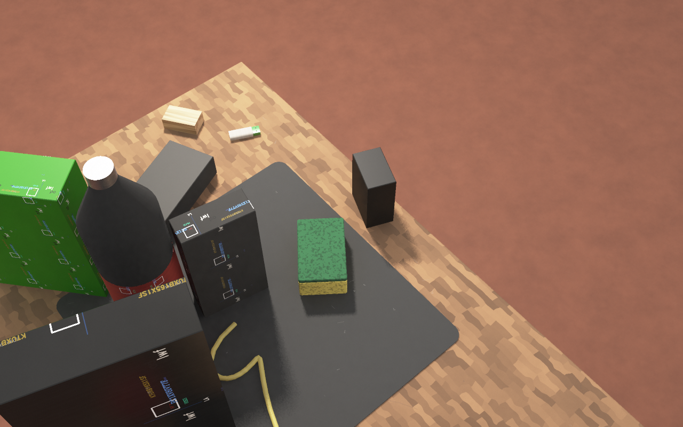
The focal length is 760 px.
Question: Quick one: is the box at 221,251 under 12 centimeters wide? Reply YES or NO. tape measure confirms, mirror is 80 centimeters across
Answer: YES

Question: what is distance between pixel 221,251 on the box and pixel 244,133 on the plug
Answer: Roughly 31.9 centimeters

